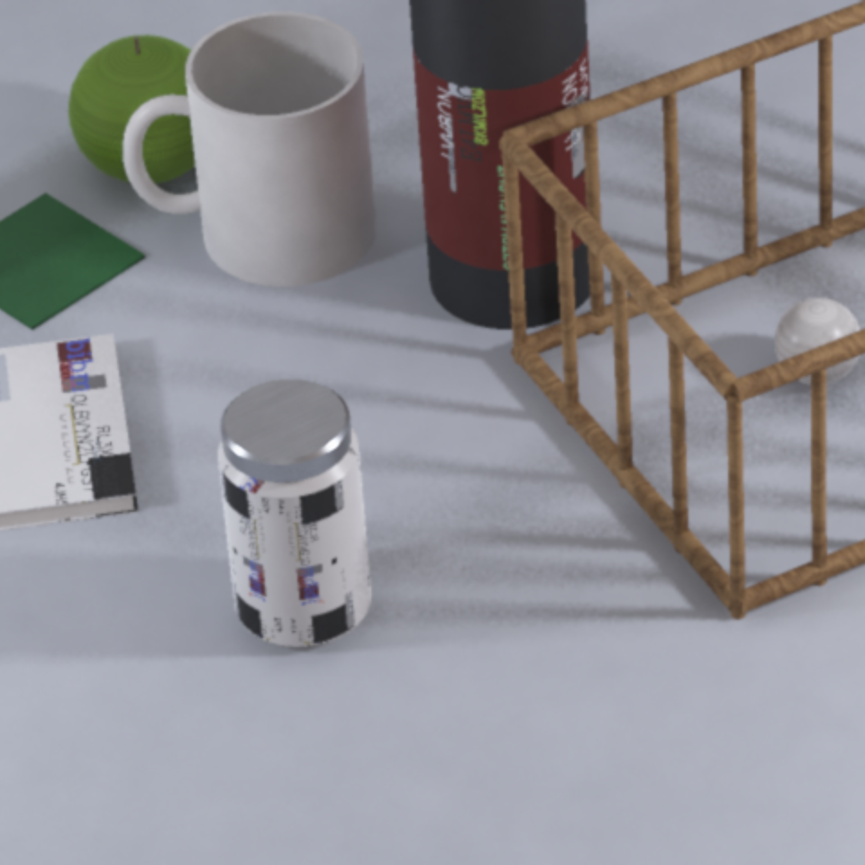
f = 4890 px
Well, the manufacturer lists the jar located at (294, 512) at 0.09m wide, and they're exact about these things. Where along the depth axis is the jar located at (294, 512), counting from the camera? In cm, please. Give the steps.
Real span: about 9.0 cm, as given
Edges: (227, 520), (363, 505)
Apparent span = sqrt((363 - 227)^2 + (520 - 505)^2) = 137 px
Distance from the camera = focal length * real span / apparent span = 4890 * 9.0 / 137 = 321.2 cm
